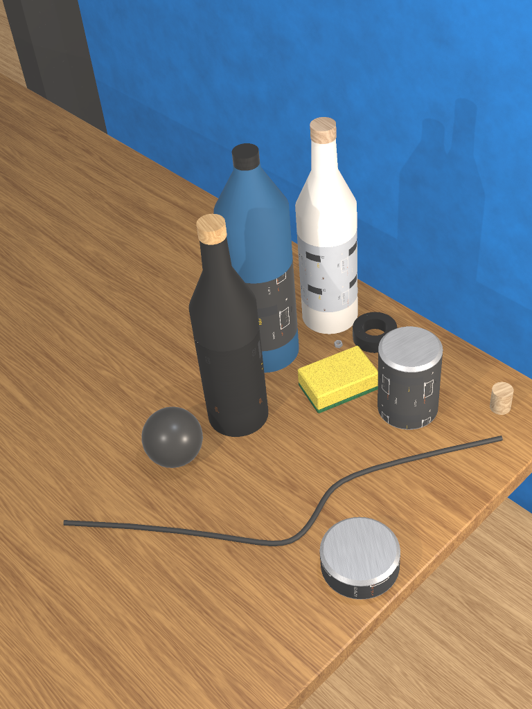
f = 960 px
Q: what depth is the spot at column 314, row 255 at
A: The spot at column 314, row 255 has a depth from the camera of 1196 millimeters.
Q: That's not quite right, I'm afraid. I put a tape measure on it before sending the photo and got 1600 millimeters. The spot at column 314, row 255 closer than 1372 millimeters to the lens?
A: No
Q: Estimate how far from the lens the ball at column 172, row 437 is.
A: The distance from the camera to the ball at column 172, row 437 is 1470 millimeters.
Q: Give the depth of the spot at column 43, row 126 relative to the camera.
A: The camera is separated from the spot at column 43, row 126 by 2288 millimeters.
